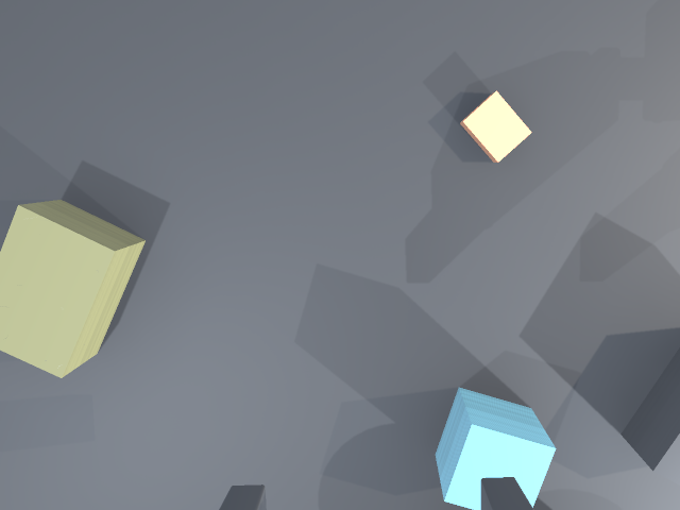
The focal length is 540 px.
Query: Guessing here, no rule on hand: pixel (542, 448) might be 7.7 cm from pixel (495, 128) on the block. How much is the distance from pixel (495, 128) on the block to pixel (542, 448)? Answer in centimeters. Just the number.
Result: 13.4
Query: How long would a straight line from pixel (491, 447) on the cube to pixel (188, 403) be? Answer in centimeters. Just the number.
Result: 14.2
